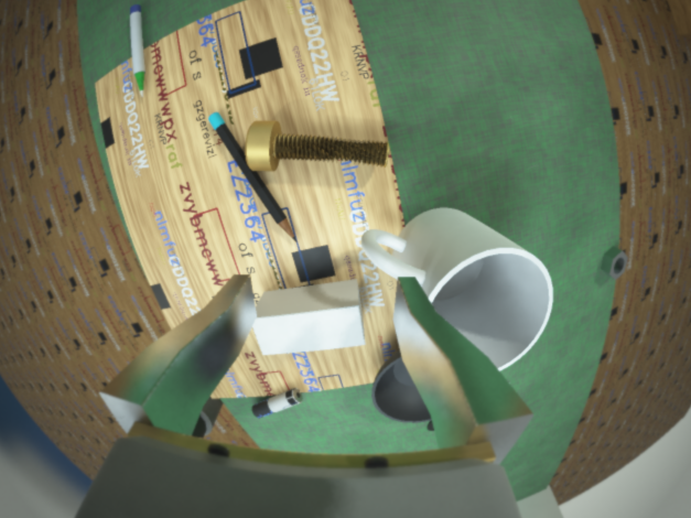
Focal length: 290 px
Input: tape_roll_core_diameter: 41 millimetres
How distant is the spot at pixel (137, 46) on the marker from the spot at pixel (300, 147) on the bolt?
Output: 196 millimetres.
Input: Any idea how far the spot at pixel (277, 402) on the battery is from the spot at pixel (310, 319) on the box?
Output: 148 millimetres.
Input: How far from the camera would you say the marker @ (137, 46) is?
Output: 169 millimetres.
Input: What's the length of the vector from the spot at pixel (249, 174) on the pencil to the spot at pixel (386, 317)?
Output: 176 millimetres.
